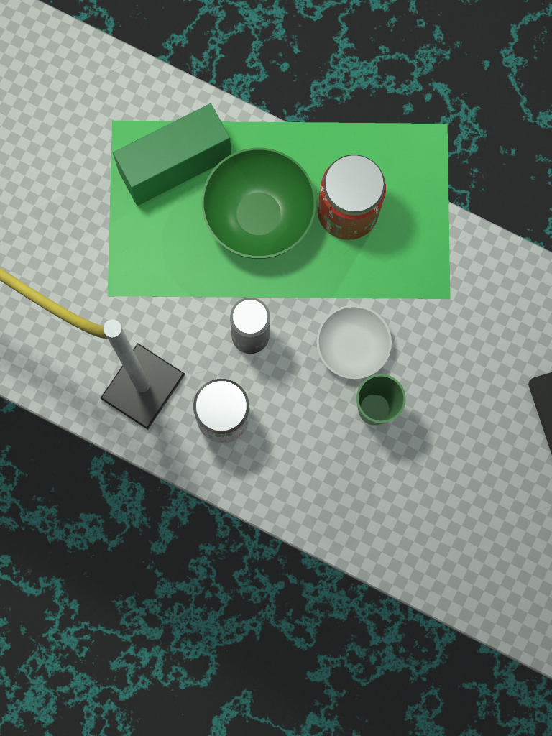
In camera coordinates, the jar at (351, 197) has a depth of 1.84 meters.
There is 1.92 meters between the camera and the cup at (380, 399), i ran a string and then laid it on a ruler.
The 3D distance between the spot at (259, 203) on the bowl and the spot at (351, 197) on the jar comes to 0.18 meters.
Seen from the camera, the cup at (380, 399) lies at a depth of 1.92 meters.
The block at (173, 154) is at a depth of 1.88 meters.
